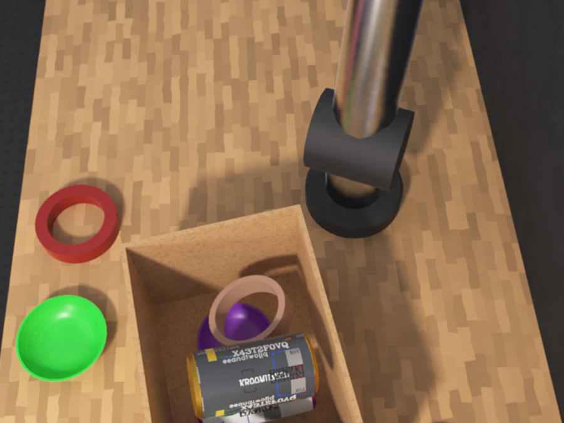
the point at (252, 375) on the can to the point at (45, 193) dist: 47.6 centimetres
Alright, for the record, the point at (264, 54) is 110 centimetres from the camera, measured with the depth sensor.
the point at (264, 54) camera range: 110 centimetres
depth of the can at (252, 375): 68 centimetres
